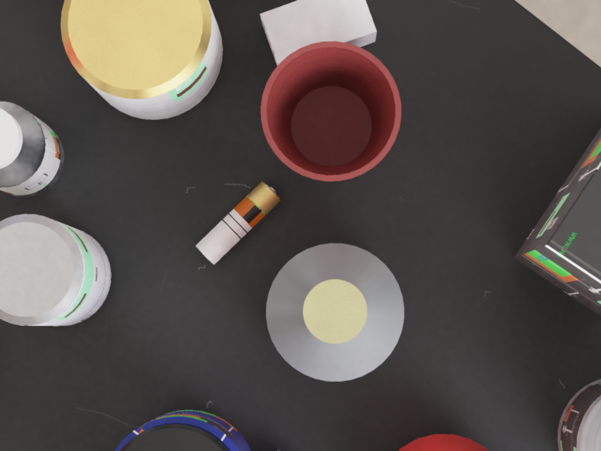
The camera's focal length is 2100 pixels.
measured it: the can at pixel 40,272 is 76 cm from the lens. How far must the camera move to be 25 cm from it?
That would be 51 cm.
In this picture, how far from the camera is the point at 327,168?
The camera is 84.6 cm from the point at 327,168.
